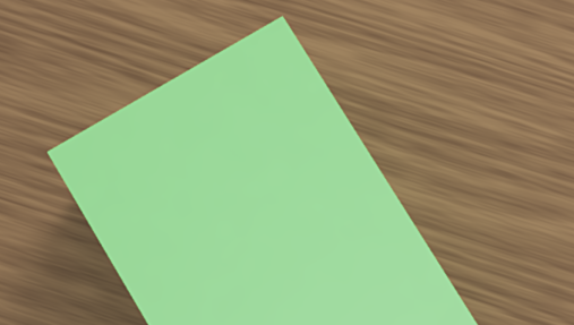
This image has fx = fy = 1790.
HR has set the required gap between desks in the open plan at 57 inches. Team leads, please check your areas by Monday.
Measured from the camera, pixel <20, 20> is 15 inches away.
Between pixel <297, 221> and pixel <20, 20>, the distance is 3 inches.
